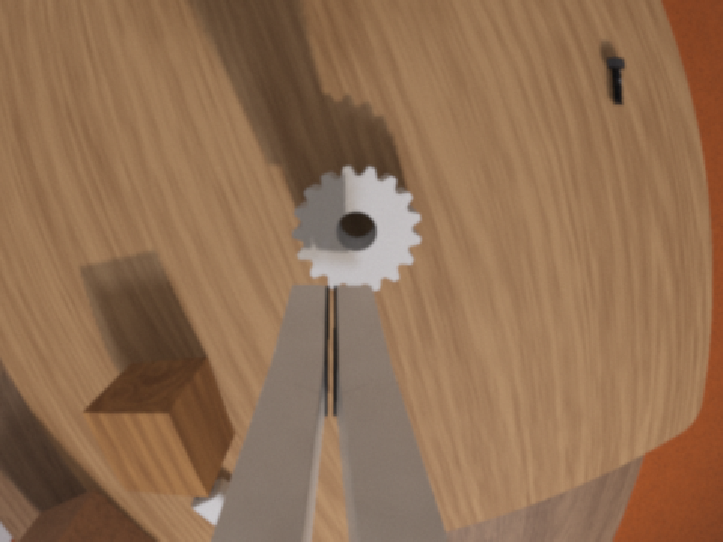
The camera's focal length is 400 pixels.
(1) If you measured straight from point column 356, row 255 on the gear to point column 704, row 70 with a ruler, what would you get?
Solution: 122.8 cm
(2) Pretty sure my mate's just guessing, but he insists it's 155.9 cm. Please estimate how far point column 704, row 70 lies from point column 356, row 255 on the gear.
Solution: 122.8 cm
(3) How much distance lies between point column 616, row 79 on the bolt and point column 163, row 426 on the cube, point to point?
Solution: 22.6 cm
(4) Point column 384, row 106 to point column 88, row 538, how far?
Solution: 29.4 cm
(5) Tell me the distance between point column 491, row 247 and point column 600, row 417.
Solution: 12.1 cm
